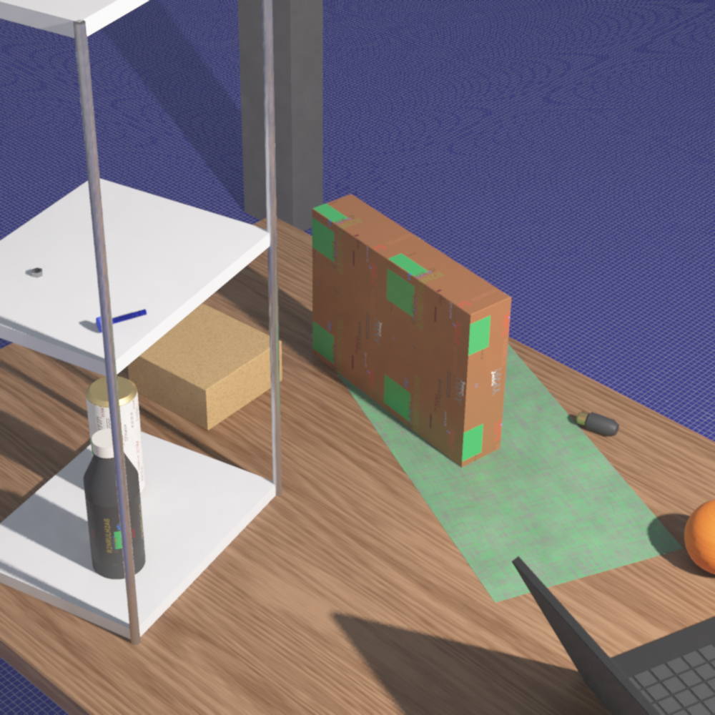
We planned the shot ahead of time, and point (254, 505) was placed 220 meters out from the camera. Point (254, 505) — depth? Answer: I think there's been a mix-up: it looks like 1.79 meters, not 220 meters.
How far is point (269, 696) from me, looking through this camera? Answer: 1.58 meters
